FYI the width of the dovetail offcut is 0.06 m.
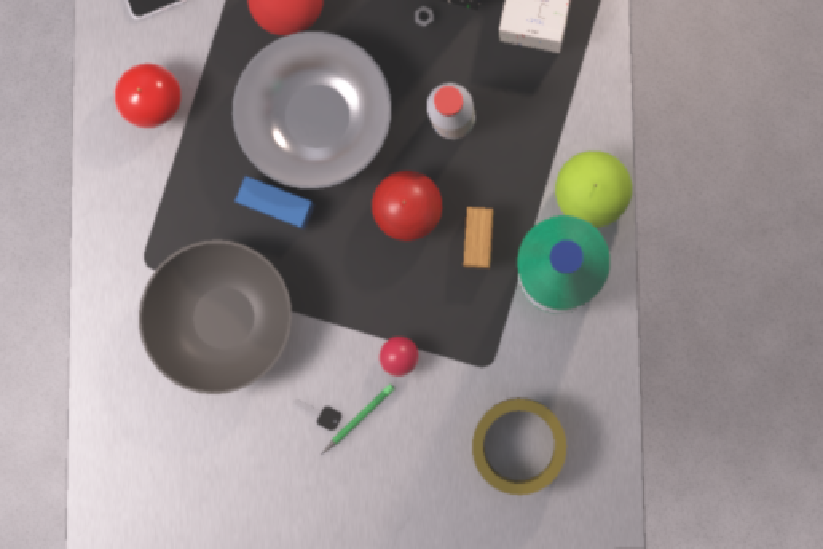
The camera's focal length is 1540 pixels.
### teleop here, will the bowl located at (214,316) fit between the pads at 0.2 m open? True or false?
True

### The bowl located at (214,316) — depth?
About 1.69 m

